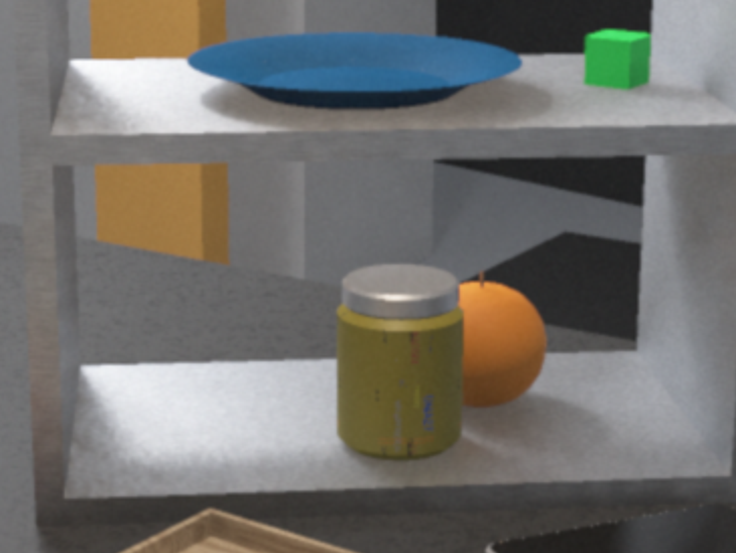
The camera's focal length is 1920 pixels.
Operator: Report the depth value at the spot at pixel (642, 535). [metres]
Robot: 1.062 meters.
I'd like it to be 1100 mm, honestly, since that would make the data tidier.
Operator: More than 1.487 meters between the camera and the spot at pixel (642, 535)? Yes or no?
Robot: No.
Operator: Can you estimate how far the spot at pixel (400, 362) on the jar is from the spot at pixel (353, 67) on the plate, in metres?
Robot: 0.201 meters.
